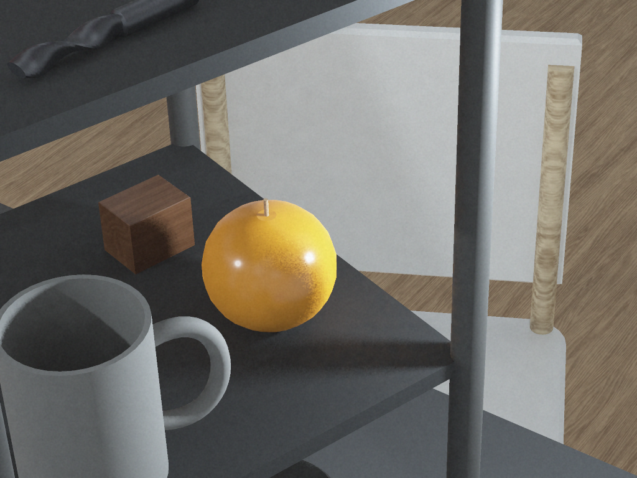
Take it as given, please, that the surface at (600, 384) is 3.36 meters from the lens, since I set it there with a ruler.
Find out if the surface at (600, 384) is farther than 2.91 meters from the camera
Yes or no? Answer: Yes
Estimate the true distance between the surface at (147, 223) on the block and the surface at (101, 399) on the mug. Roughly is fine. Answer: About 0.28 meters
